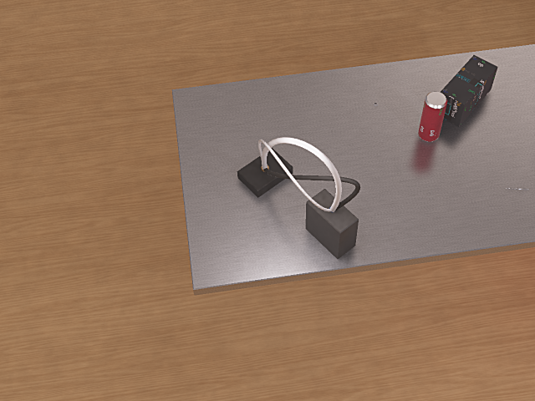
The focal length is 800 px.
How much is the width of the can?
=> 5 cm
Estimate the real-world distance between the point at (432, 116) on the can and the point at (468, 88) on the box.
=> 14 cm
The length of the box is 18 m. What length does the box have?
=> It looks closer to 18 cm, so I'd double-check that 18 m.
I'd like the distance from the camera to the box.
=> 198 cm
